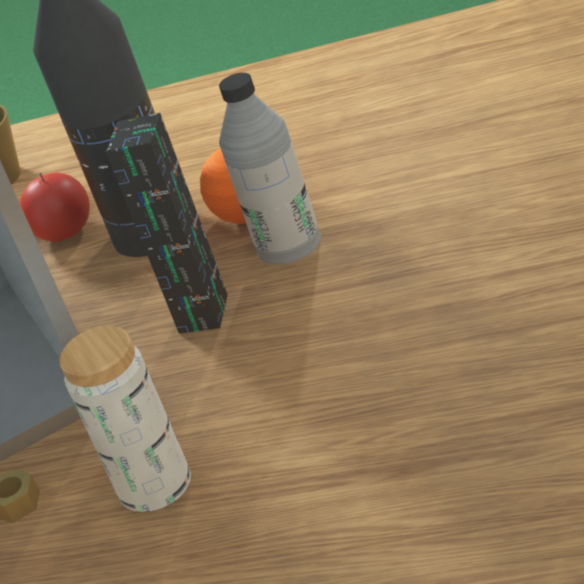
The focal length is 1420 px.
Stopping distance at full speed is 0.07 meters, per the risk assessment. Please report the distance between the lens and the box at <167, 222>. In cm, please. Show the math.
Real size: about 21.0 cm
Edges: (128, 119), (206, 329)
Size in pixels = sqrt((206 - 128)^2 + (329 - 119)^2) = 224 px
Depth = focal length * real size / size in pixels = 1420 * 21.0 / 224 = 133.1 cm
